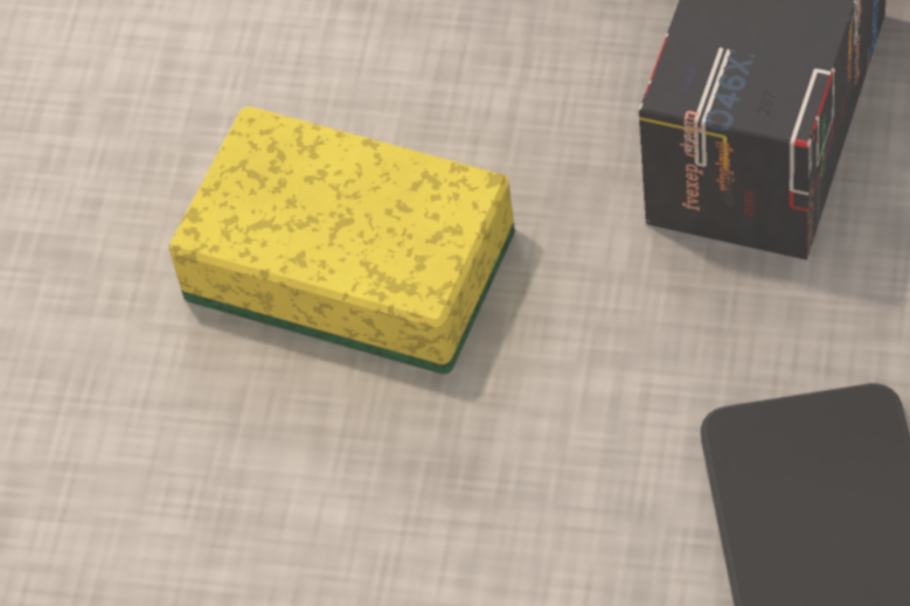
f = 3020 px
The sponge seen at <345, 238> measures 0.074 m across.
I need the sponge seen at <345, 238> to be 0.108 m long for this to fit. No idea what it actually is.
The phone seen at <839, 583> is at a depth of 1.014 m.
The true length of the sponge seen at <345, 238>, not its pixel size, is 0.11 m.
